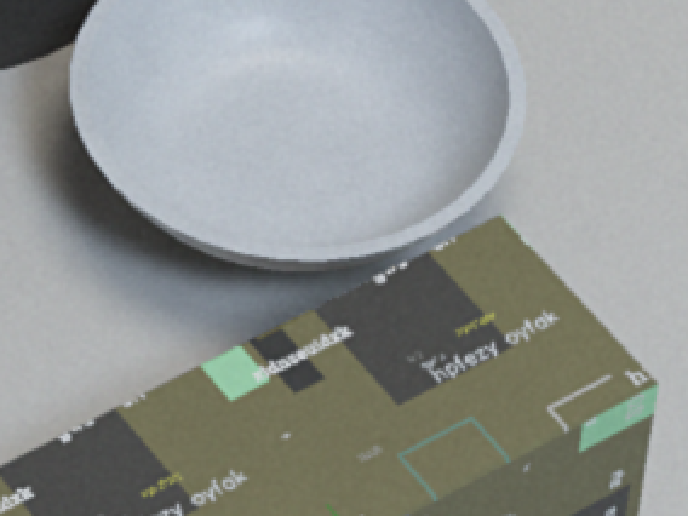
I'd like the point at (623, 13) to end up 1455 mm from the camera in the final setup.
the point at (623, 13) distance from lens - 1133 mm.
